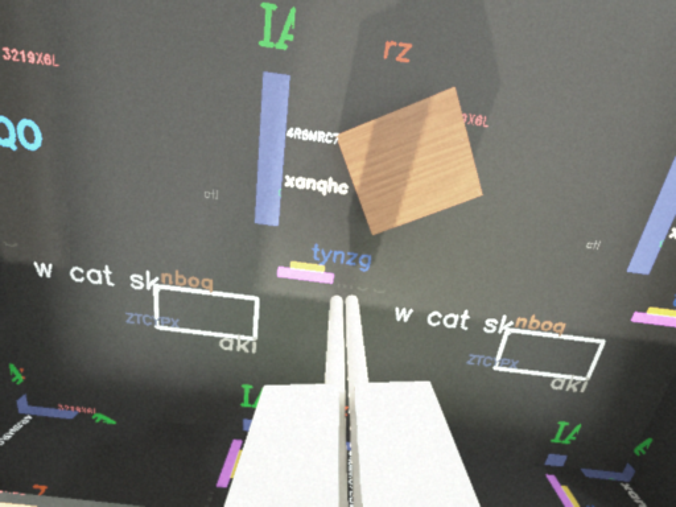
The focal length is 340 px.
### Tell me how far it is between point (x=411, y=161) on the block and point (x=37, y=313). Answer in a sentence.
The distance from point (x=411, y=161) on the block to point (x=37, y=313) is 15.9 centimeters.

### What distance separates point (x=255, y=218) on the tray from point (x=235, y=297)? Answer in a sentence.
The vector from point (x=255, y=218) on the tray to point (x=235, y=297) has a length of 3.4 centimeters.

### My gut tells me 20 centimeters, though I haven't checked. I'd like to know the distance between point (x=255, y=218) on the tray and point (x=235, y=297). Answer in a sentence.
Taking depth into account, point (x=255, y=218) on the tray and point (x=235, y=297) are 3.4 centimeters apart.

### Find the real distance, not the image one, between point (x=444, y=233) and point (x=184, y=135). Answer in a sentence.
In the real scene, point (x=444, y=233) and point (x=184, y=135) are separated by 9.9 centimeters, point to point.

